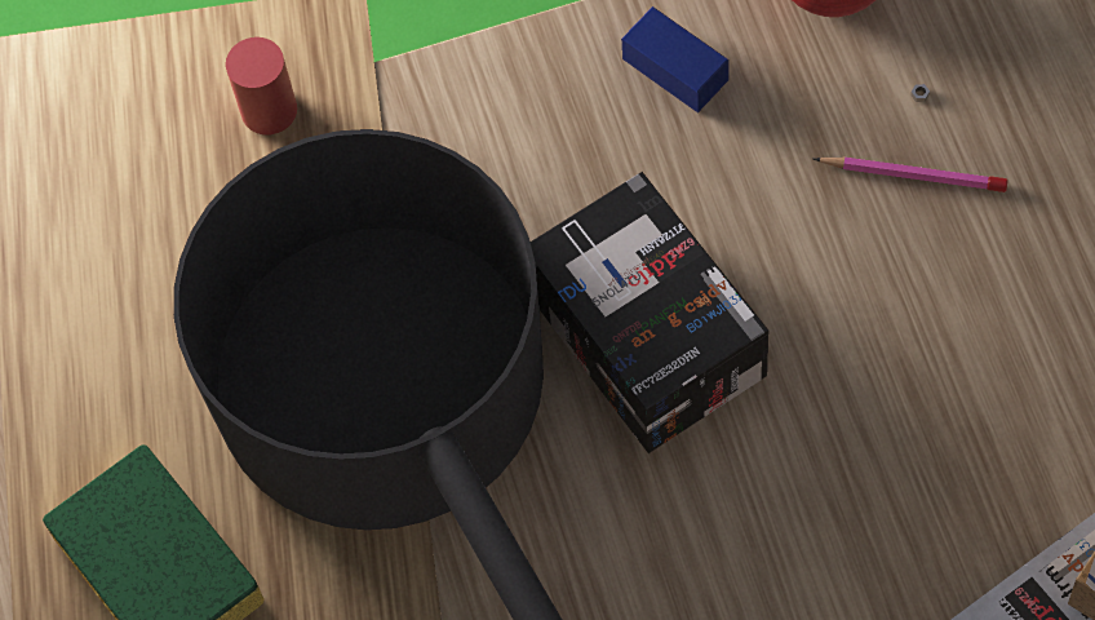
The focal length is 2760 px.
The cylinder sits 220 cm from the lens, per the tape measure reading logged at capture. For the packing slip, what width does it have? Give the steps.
Distance from the camera ≈ 220.0 cm (as stated)
Opposite edges: (233, 94), (288, 78)
Span in the image = √((288 - 233)² + (94 - 78)²) = 57 px
Physical span = distance from the camera × span in the image / focal length = 220.0 × 57 / 2760 = 4.5 cm
